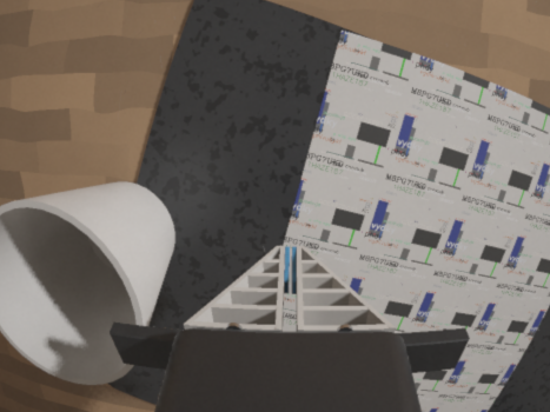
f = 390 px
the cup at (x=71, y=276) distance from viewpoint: 8.2 inches
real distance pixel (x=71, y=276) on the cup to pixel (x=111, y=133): 3.5 inches
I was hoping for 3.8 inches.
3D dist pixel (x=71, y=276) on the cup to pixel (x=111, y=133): 3.5 inches
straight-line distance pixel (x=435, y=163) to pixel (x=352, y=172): 2 inches
